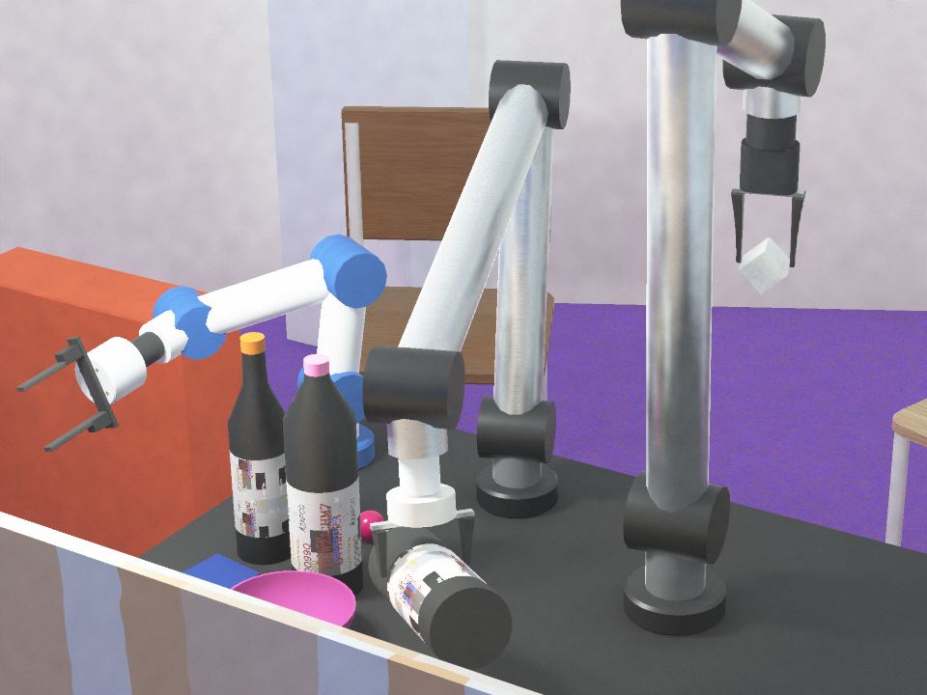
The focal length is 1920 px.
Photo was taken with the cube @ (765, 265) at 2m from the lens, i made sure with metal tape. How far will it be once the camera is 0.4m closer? 1.6m
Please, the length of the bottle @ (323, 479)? 0.23m
